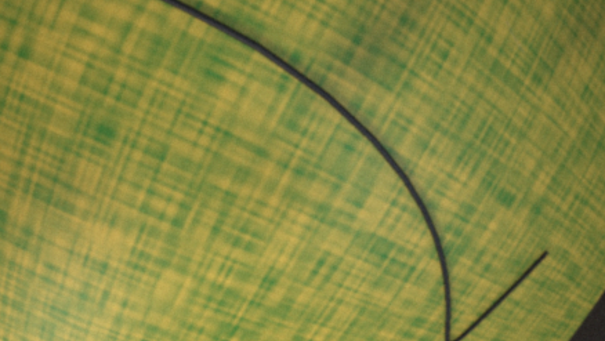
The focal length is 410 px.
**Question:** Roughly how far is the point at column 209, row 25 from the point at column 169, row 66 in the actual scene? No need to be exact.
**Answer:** Approx. 0.02 metres

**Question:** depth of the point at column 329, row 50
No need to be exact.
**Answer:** Approx. 0.16 metres

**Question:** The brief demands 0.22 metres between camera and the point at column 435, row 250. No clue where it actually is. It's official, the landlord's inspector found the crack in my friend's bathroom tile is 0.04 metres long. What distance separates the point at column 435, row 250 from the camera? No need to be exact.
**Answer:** Approx. 0.2 metres

